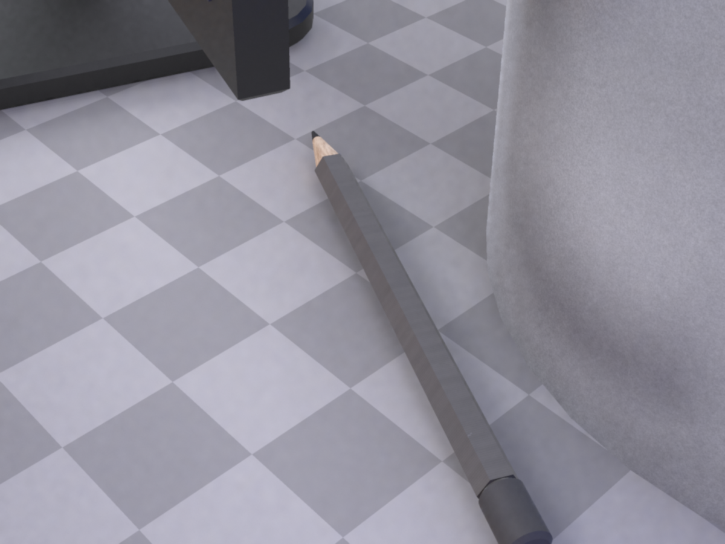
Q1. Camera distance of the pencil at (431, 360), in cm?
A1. About 22.9 centimeters

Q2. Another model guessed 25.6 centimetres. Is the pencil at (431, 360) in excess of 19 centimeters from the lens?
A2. Yes

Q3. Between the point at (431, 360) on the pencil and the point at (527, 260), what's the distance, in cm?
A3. About 3 centimeters

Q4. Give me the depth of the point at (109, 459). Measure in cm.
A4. About 21.9 centimeters

